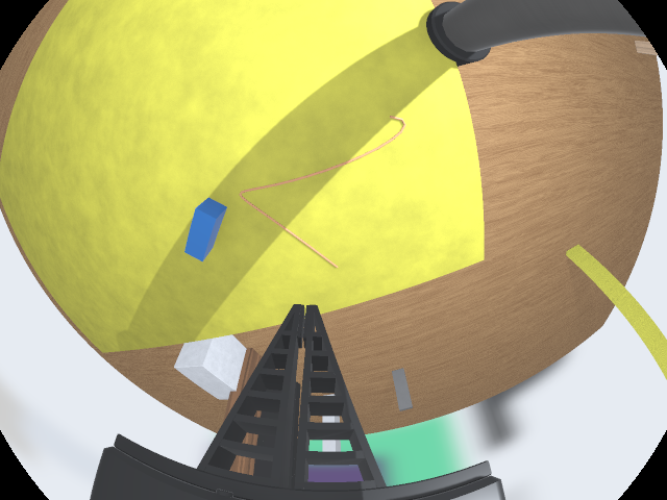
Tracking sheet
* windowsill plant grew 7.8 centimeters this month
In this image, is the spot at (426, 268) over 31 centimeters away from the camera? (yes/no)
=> Yes
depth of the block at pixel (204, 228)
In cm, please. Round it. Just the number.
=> 28
